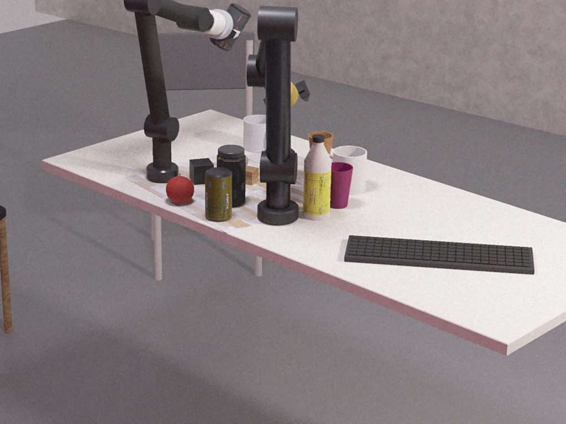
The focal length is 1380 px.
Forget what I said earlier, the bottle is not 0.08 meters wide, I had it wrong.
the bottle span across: 0.07 meters
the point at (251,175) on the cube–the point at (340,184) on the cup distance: 0.28 meters
